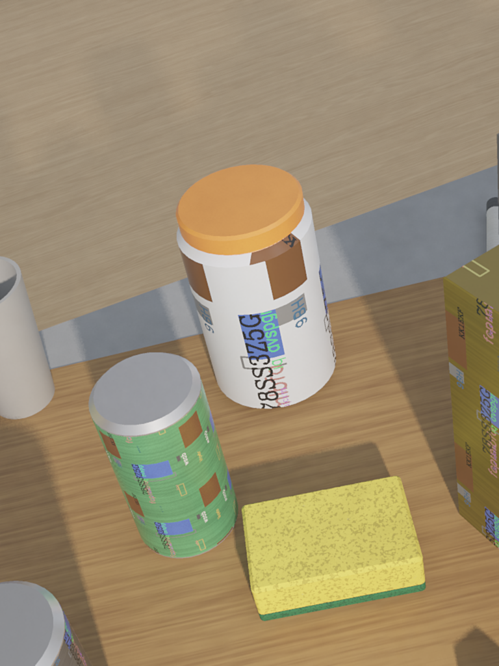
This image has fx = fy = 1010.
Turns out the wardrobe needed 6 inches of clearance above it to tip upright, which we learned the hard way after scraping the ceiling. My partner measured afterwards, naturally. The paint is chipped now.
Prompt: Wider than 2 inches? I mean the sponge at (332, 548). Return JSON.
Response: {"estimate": true}

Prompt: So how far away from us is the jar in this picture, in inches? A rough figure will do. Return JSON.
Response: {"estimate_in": 25}

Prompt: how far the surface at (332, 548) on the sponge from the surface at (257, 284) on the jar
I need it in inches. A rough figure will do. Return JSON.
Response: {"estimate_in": 7}

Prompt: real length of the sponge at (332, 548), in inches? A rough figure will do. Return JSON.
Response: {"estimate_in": 4}

